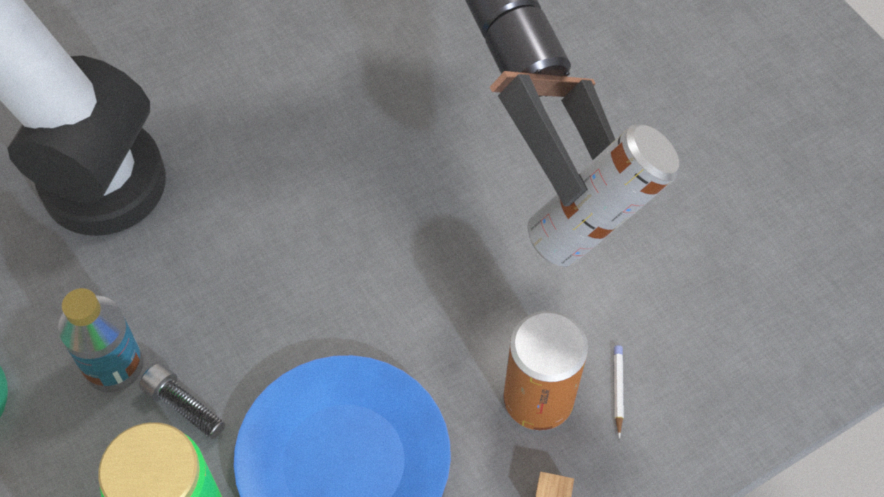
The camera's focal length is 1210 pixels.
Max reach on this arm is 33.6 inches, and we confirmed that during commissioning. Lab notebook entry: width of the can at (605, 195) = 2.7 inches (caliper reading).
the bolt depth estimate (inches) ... 57.5
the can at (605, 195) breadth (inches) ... 2.7
